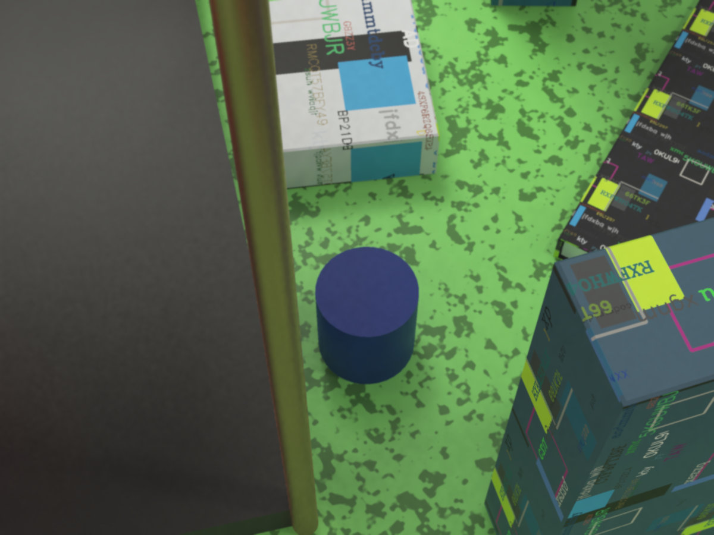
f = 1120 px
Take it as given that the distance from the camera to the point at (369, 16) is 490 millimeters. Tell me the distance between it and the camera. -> 490 millimeters
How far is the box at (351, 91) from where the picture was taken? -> 468 millimeters
